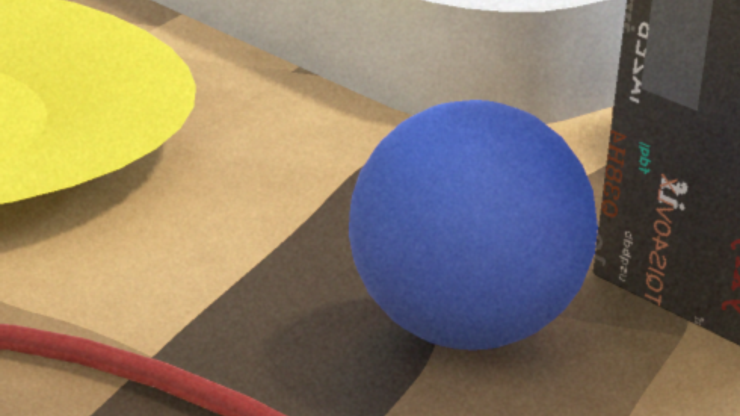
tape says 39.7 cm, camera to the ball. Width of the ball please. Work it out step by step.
Depth = 39.7 cm, as given
Edges: (349, 224), (597, 224)
Apparent span = 597 - 349 = 248 px
Focal length ≈ 1940 px
True span = depth * apparent span / focal length = 39.7 * 248 / 1940 = 5.1 cm
